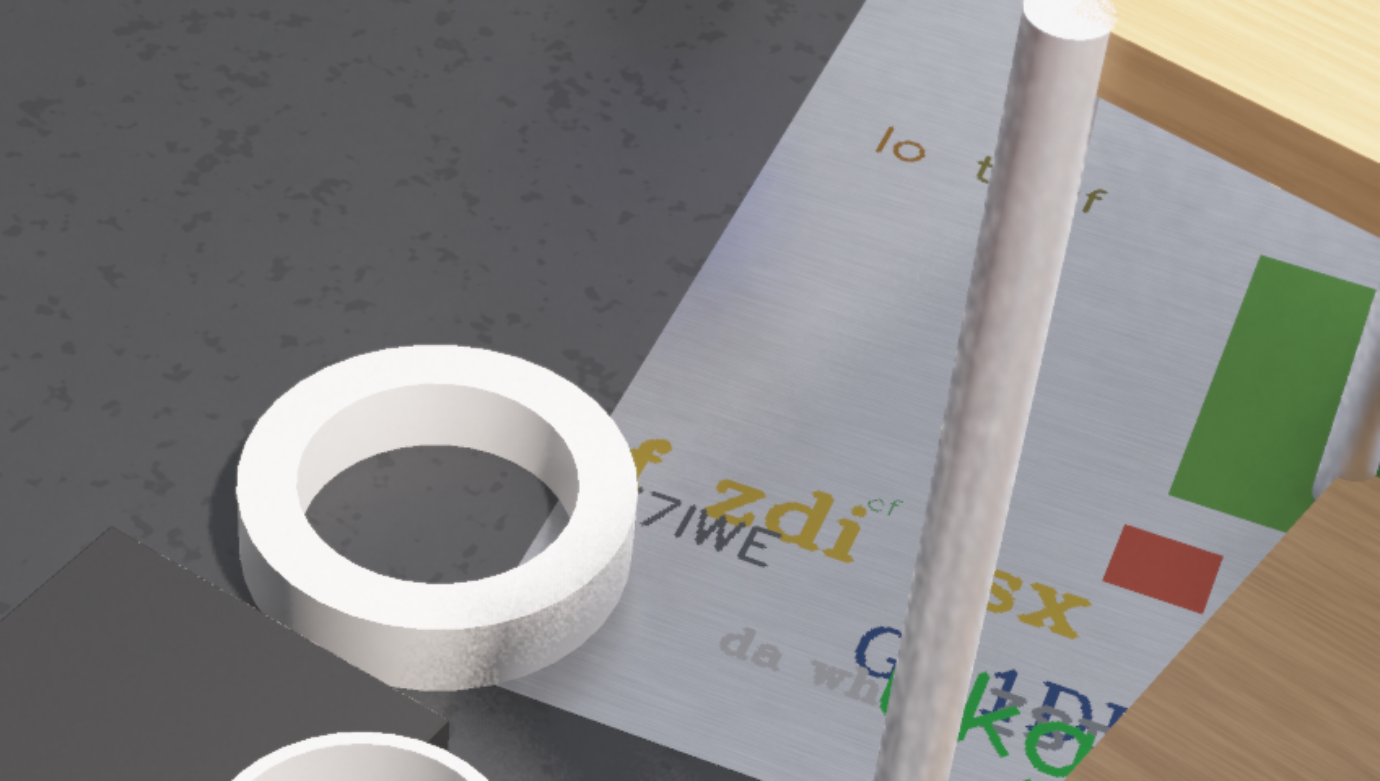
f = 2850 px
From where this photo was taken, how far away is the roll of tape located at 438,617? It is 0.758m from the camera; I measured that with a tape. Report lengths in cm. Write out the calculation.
Distance from the camera ≈ 75.8 cm (your figure)
So the depth is 75.8 cm.
